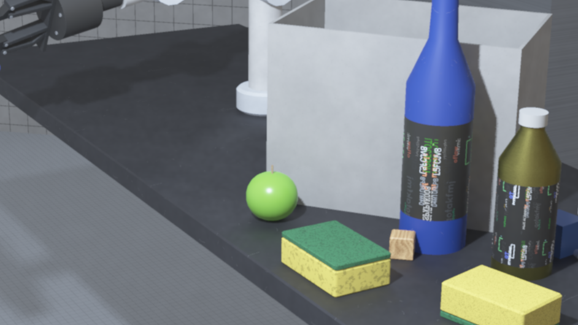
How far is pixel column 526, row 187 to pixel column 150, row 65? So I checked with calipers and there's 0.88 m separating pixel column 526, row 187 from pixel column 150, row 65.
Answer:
0.88 m
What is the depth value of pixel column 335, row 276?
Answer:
1.18 m
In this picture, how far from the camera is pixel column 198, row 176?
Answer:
1.49 m
